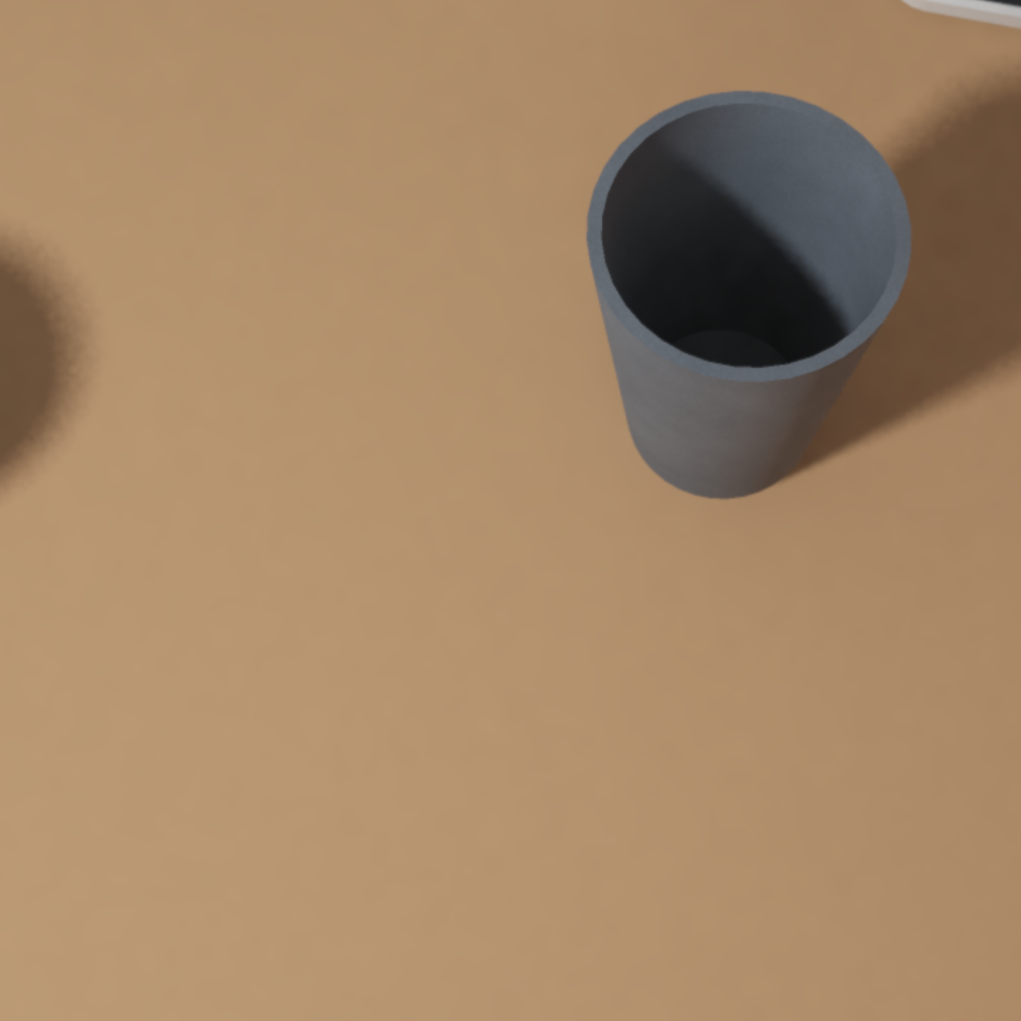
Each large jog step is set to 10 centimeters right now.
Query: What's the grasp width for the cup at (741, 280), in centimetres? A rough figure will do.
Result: about 6 centimeters
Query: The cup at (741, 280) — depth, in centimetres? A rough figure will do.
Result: about 49 centimeters
